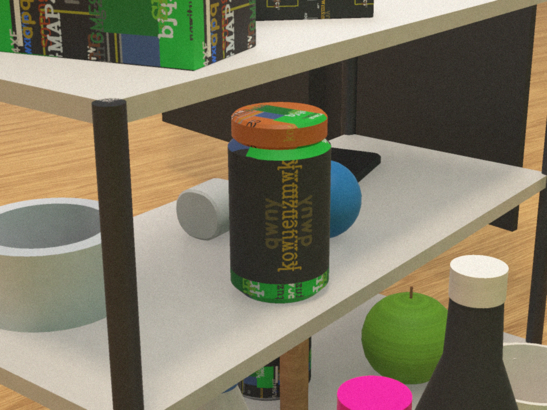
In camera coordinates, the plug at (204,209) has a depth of 68.5 centimeters.
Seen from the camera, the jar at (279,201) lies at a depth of 57 centimeters.
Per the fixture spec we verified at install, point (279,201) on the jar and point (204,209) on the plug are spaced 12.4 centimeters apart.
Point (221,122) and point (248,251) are 65.8 centimeters apart.
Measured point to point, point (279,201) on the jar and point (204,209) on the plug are 12.4 centimeters apart.
